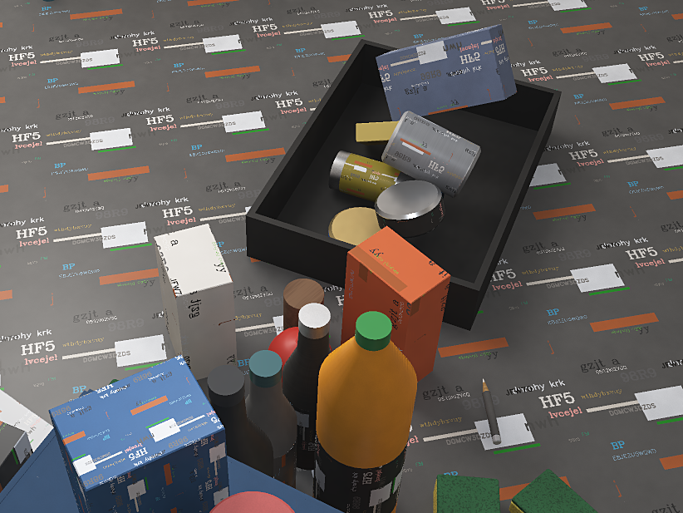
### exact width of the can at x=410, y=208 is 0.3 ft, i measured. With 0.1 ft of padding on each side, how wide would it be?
0.5 ft

